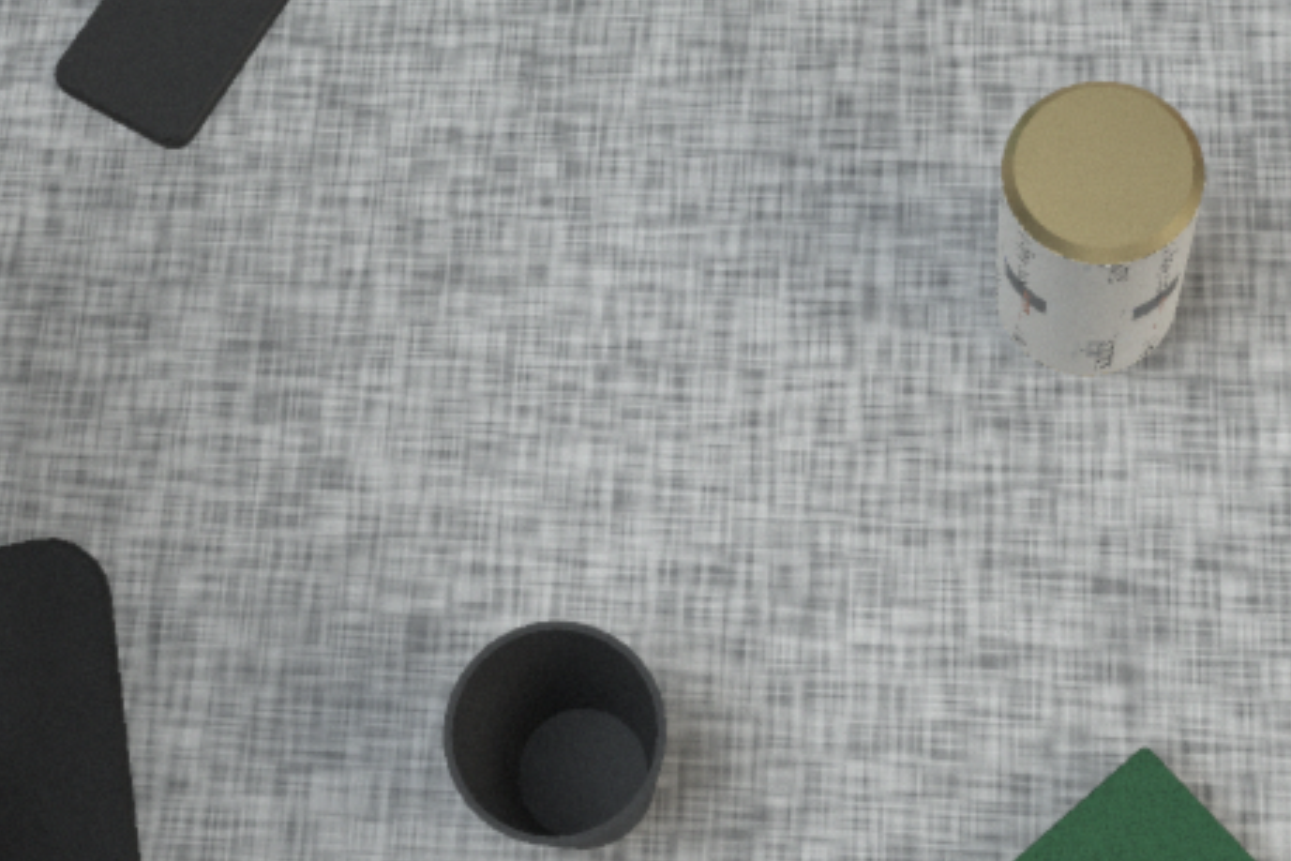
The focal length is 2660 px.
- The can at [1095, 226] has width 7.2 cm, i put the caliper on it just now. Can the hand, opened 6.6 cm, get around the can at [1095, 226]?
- no
